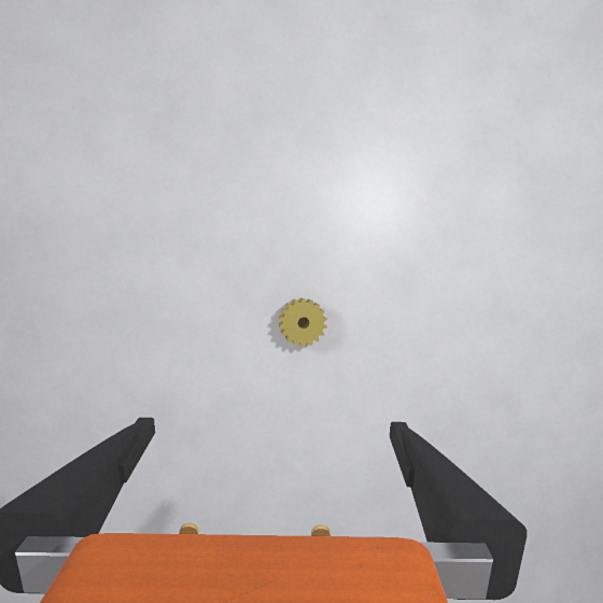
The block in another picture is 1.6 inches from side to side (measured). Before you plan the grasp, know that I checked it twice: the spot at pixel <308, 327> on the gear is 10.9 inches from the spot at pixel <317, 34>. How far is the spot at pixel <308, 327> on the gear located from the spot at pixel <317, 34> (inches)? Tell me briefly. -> 10.9 inches
